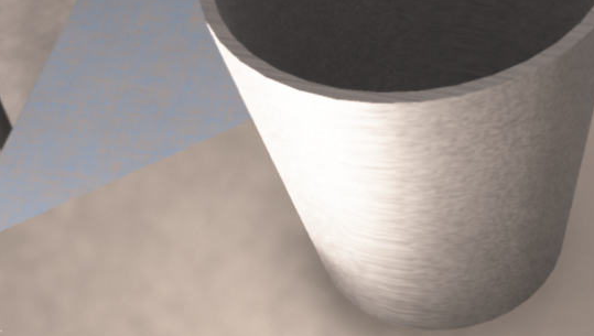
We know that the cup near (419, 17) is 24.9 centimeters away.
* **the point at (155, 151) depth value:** 74.8 centimeters.
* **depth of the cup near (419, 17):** 24.9 centimeters.
